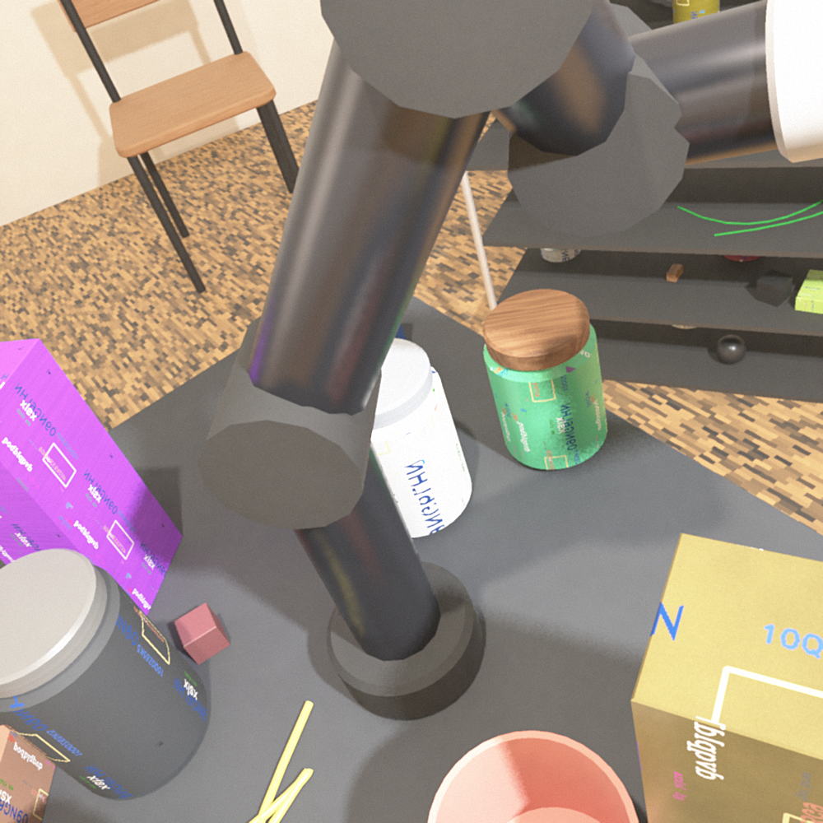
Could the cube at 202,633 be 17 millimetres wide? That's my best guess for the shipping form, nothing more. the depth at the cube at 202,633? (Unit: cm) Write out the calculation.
True size ≈ 2.6 cm
Opposite edges: (182, 645), (219, 622)
Apparent size = √((219 − 182)² + (645 − 622)²) = 44 px
Focal length ≈ 800 px
Distance = focal length × true size ÷ apparent size = 800 × 2.6 ÷ 44 = 47.3 cm
